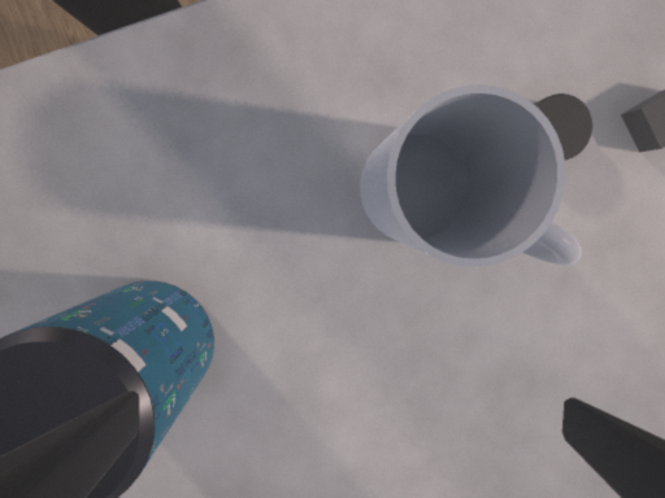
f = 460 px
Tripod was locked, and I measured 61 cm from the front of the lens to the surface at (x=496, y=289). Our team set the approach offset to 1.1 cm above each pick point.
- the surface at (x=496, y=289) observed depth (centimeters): 61
